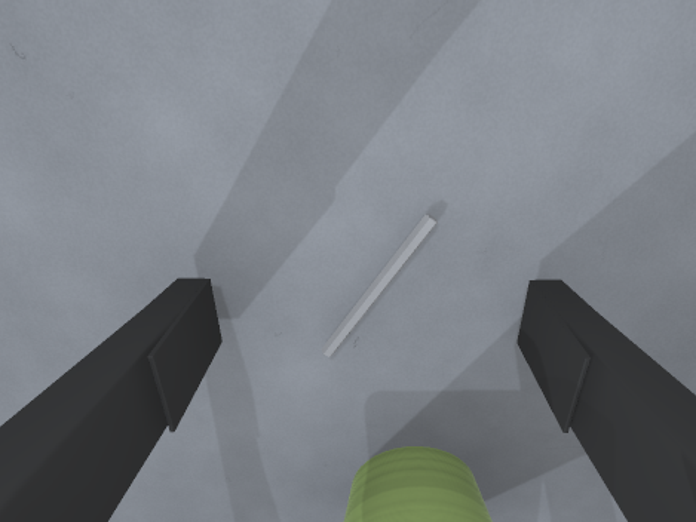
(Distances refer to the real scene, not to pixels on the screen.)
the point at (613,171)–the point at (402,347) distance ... 3.2 in
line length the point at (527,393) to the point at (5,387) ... 7.5 in
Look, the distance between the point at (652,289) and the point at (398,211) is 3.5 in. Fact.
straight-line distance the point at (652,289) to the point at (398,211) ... 3.5 in
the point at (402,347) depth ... 5.8 in
